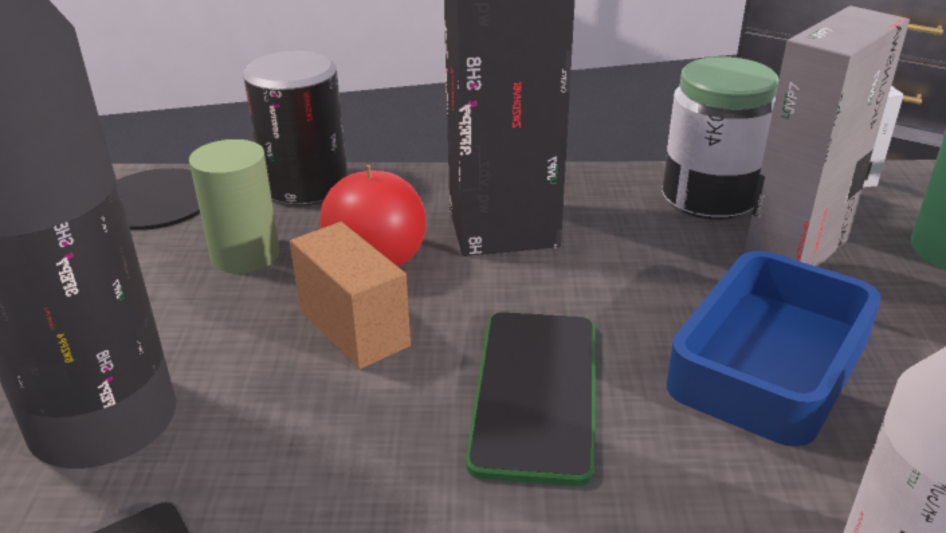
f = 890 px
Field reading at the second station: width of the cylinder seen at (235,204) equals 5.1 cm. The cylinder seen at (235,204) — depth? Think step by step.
Physical span = 5.1 cm (your figure)
Opposite edges: (200, 212), (272, 200)
Span in pixels = sqrt((272 - 200)^2 + (212 - 200)^2) = 73 px
Distance = focal length * physical span / span in pixels = 890 * 5.1 / 73 = 62.2 cm
